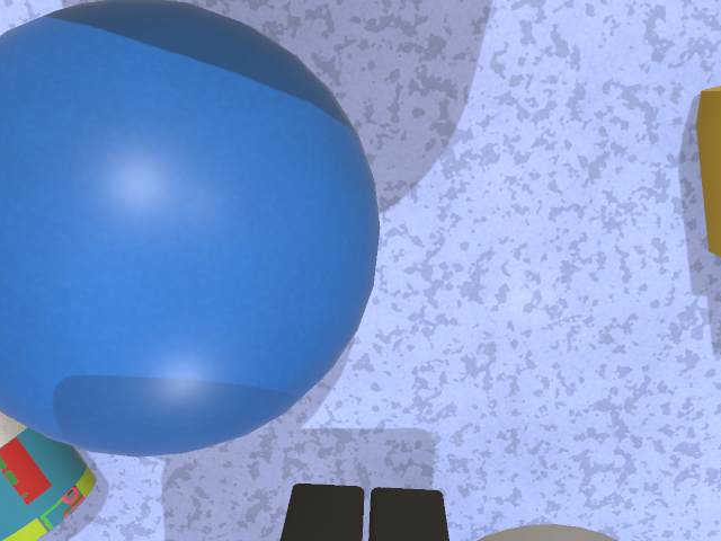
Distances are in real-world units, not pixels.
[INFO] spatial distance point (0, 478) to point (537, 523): 0.115 m
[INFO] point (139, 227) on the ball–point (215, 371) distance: 0.019 m
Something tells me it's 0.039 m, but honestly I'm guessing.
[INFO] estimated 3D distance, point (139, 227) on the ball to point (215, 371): 0.019 m
